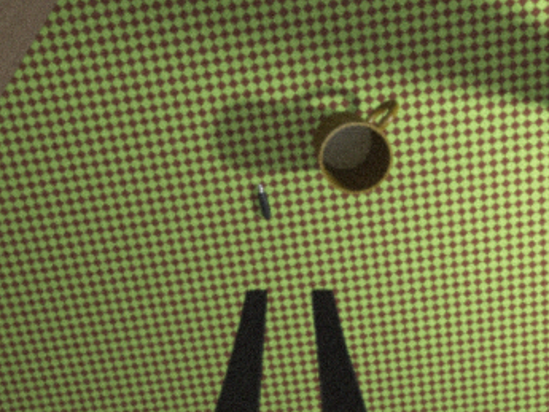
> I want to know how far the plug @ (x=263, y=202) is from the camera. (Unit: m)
0.532 metres.
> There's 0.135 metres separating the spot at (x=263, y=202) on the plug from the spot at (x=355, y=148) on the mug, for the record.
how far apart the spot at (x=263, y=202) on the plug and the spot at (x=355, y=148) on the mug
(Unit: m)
0.135 metres.
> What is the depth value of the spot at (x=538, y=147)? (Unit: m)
0.509 metres.
